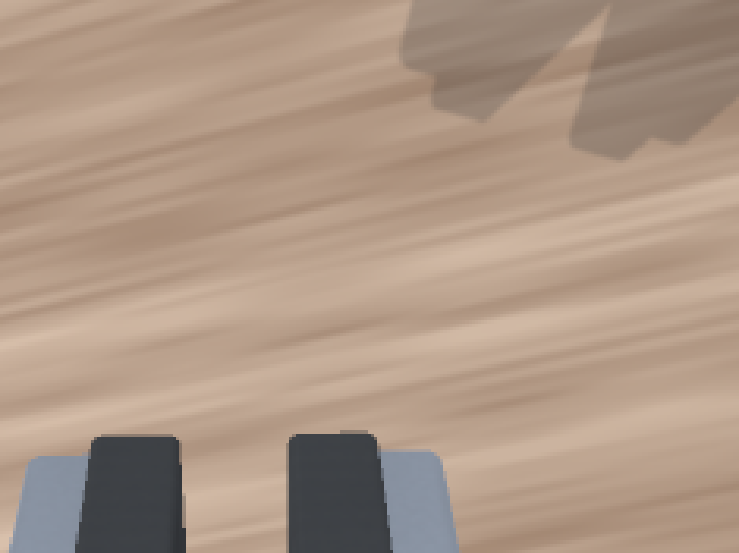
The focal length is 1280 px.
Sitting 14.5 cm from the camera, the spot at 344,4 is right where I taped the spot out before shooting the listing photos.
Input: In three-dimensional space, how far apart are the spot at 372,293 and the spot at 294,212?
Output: 1.3 cm.
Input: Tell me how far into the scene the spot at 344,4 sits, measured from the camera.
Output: 14.5 cm.
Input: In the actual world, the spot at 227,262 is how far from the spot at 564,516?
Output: 5 cm.
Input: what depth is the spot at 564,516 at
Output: 15.4 cm.
